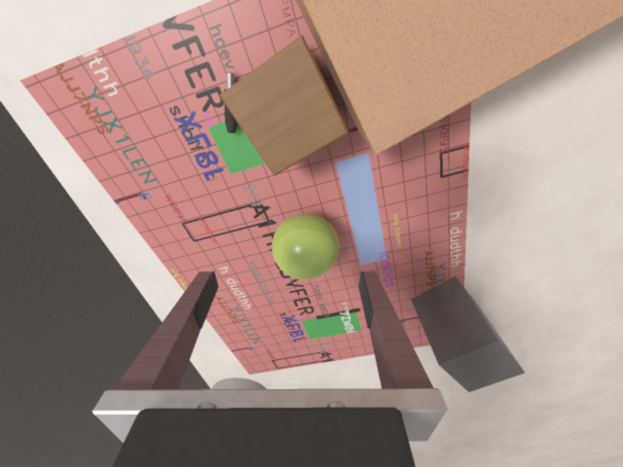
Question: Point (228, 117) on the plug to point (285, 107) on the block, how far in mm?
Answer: 64 mm

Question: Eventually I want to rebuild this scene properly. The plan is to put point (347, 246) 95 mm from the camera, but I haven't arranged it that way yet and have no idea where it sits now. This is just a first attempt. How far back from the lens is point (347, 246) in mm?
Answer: 257 mm

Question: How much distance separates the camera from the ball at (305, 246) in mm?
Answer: 193 mm

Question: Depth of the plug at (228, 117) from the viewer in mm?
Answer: 184 mm

